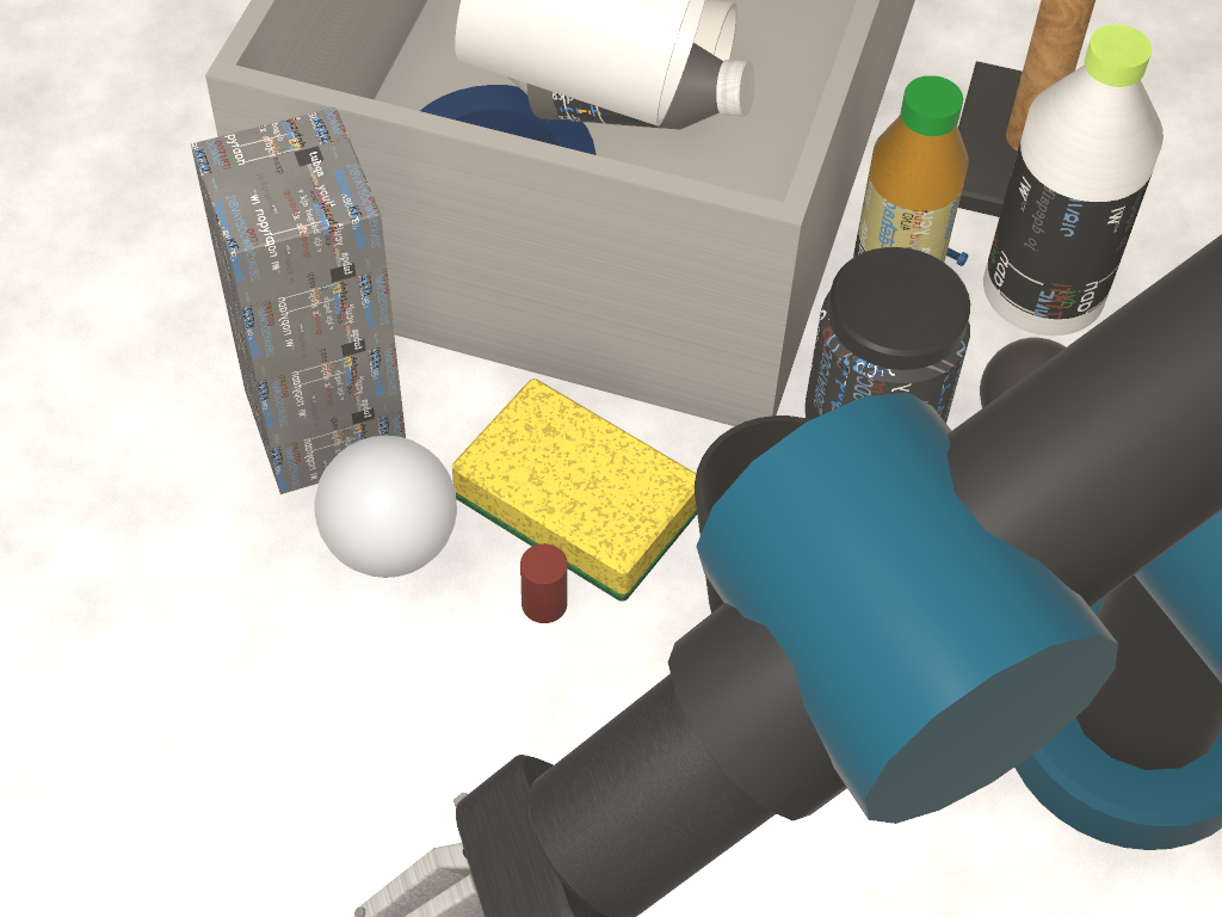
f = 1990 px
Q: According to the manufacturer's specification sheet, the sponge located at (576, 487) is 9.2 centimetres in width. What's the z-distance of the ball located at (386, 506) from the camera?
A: ~118.7 centimetres
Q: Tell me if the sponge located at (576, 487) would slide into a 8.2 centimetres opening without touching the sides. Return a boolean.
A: false
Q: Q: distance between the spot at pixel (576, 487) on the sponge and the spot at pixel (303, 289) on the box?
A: ~22.4 centimetres
